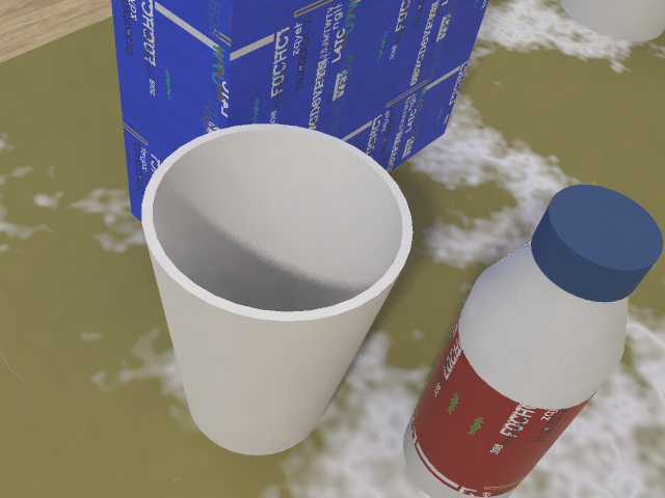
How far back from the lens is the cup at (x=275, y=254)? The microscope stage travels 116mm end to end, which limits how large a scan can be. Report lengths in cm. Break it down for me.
Actual span ≈ 10.5 cm
Edges: (252, 124), (325, 410)
Apparent span = √((325 − 252)² + (410 − 124)²) = 295 px
Focal length ≈ 720 px
Depth = focal length × actual span ÷ apparent span = 720 × 10.5 ÷ 295 = 25.6 cm
